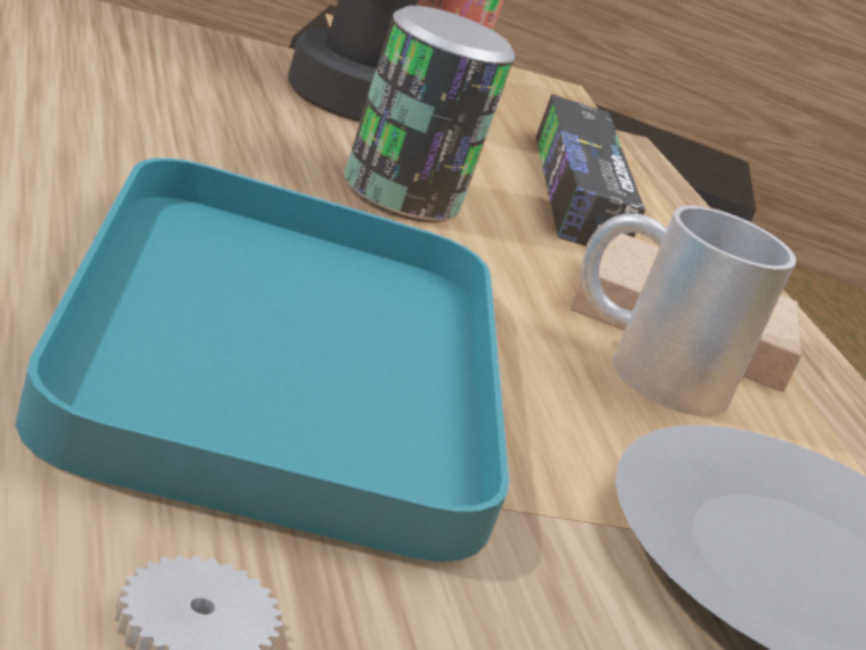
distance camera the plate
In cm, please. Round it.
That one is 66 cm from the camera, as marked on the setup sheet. 66 cm
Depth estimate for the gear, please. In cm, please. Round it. 48 cm
